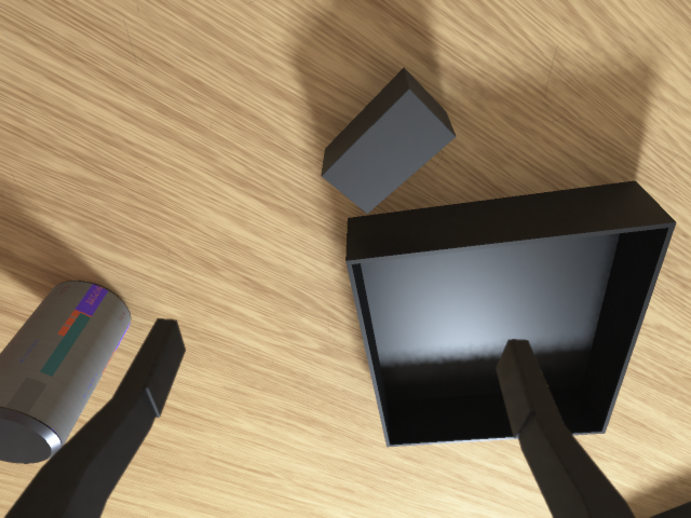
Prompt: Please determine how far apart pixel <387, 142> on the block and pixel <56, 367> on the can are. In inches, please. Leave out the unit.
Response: 10.4

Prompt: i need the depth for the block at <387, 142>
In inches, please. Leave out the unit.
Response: 9.6

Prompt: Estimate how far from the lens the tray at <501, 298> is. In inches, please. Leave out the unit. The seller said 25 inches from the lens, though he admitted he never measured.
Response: 14.1

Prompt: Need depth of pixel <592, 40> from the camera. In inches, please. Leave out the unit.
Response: 9.6

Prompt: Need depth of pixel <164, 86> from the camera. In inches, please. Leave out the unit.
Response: 10.4

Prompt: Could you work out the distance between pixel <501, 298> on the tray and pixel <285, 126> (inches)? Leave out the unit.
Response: 8.4

